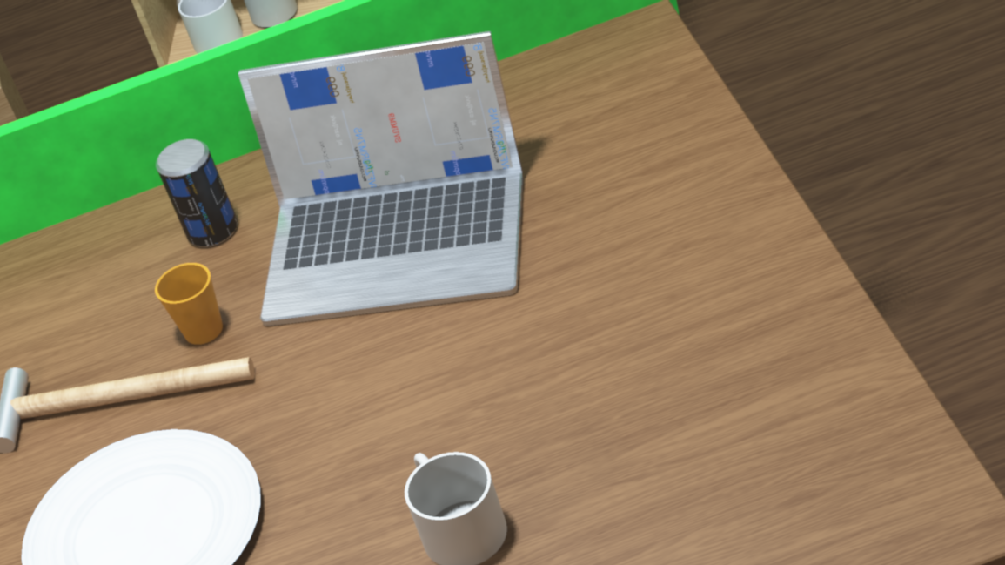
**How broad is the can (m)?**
0.06 m

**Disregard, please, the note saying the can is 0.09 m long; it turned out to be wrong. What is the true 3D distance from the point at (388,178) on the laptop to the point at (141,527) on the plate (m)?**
0.55 m

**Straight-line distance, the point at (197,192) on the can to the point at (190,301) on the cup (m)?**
0.18 m

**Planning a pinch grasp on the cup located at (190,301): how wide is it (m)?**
0.06 m

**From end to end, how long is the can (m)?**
0.13 m

